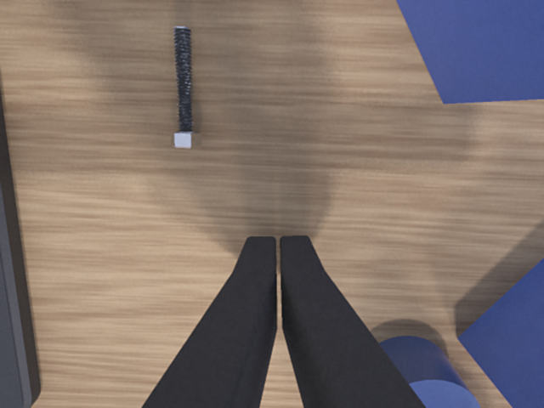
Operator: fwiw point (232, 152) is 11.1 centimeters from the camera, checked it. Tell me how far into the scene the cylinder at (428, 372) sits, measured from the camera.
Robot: Around 10.9 centimeters
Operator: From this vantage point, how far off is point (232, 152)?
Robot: 11.1 centimeters
